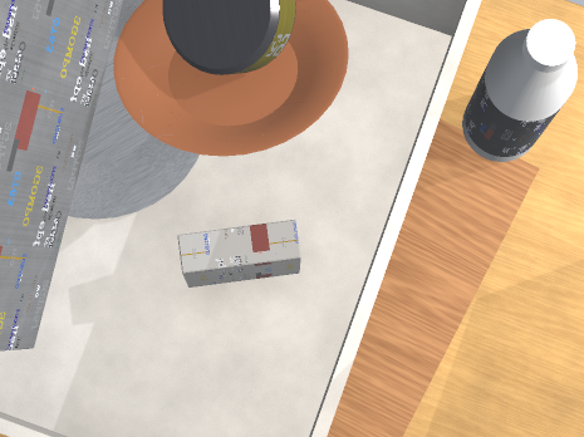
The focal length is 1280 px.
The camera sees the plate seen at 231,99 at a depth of 868 mm.
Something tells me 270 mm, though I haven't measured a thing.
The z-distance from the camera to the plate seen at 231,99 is 868 mm.
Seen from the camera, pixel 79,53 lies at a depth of 836 mm.
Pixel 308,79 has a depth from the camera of 867 mm.
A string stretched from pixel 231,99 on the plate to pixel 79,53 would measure 106 mm.
